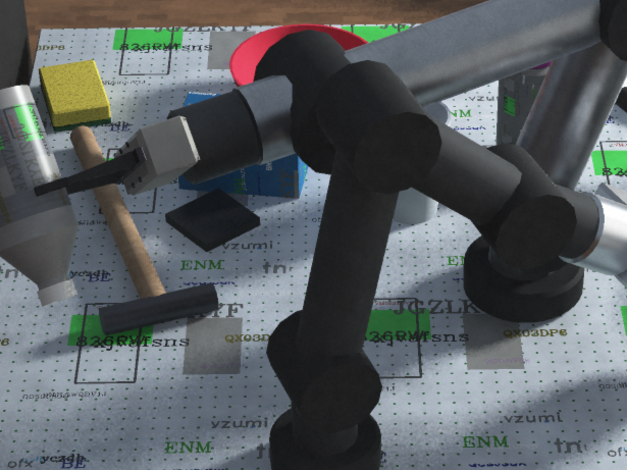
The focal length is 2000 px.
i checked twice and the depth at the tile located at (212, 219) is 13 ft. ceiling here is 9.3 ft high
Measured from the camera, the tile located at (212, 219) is 13 ft away.
